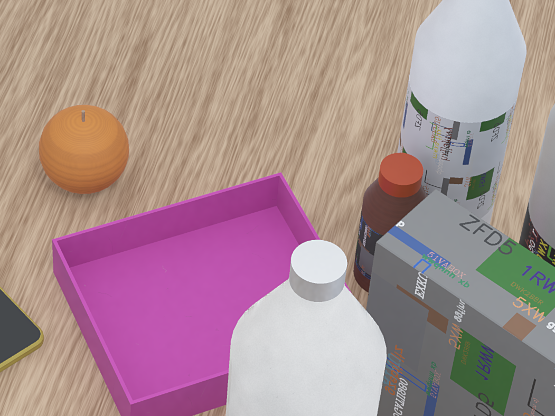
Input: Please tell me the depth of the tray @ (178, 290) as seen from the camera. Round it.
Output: ~5 ft.
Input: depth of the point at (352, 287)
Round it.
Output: ~5 ft.
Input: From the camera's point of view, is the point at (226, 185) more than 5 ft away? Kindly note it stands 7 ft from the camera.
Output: Yes.
